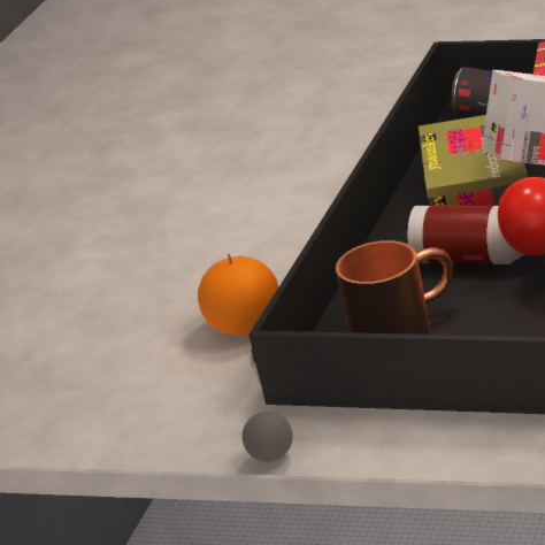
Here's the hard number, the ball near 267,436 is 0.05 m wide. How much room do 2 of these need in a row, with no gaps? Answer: 0.1 m
